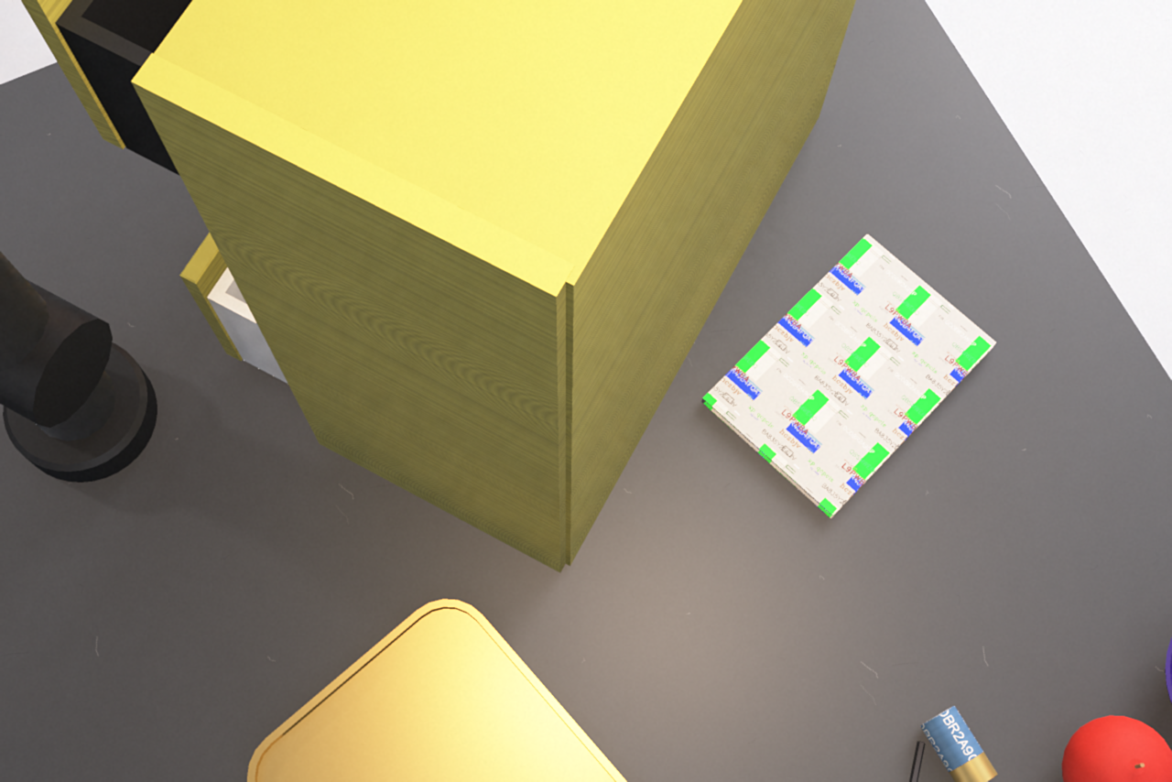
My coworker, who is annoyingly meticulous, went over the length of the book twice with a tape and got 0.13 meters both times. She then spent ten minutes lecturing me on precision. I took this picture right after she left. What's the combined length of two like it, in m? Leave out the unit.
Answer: 0.26
